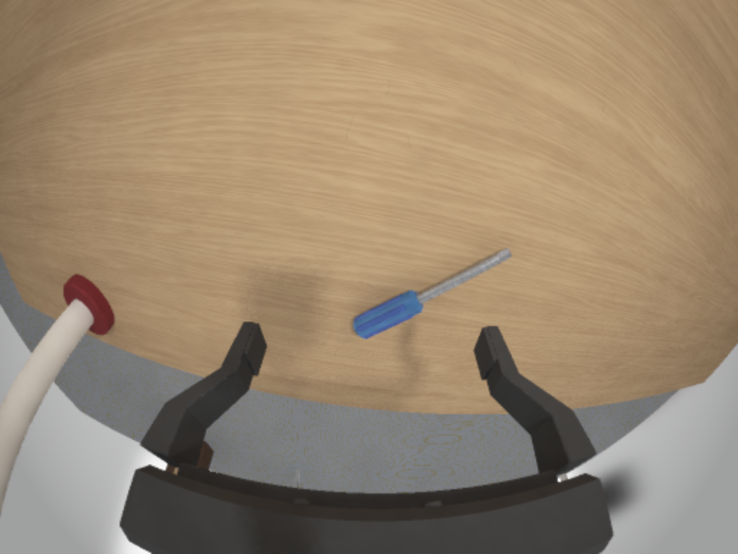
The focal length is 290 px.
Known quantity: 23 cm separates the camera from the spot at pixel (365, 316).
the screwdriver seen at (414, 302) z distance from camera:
21 cm
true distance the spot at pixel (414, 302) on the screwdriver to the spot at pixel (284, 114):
16 cm
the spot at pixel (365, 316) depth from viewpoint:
23 cm
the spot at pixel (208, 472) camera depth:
6 cm
